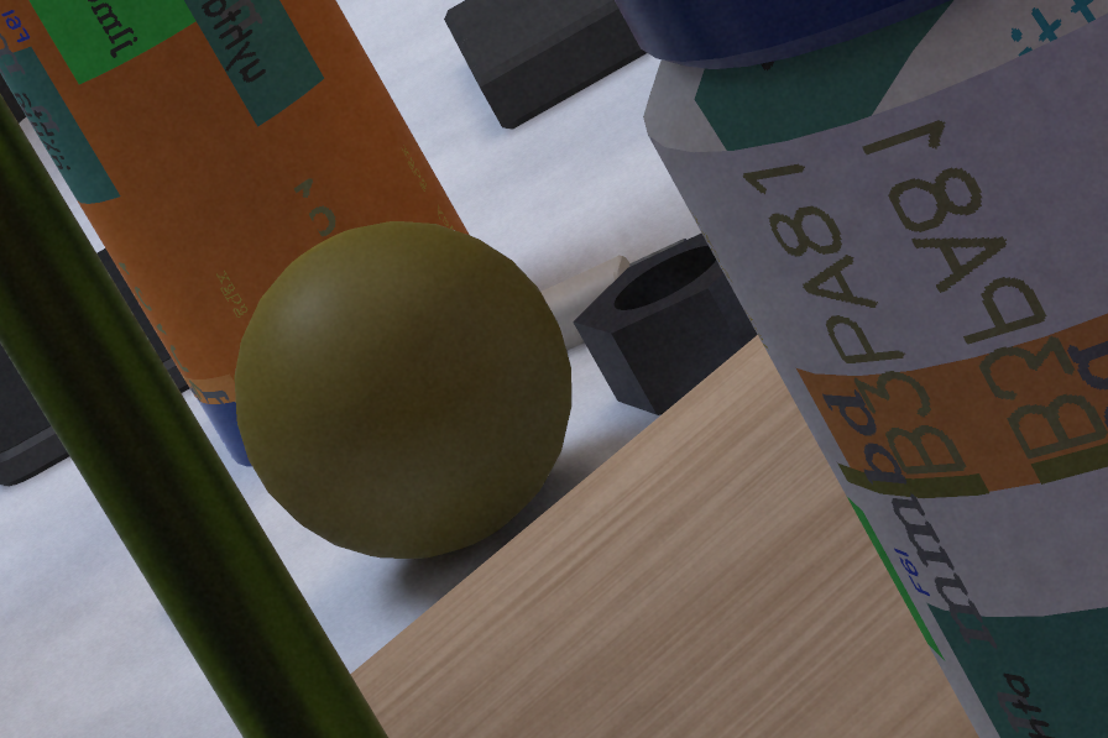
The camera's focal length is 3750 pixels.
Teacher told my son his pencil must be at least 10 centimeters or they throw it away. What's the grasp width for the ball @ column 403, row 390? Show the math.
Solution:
Distance from the camera ~ 62.0 cm
Edge pixels: (284, 270), (522, 508)
Span in pixels = sqrt((522 - 284)**2 + (508 - 270)**2) = 337 px
True span = distance from the camera * span in pixels / focal length = 62.0 * 337 / 3750 = 5.6 cm
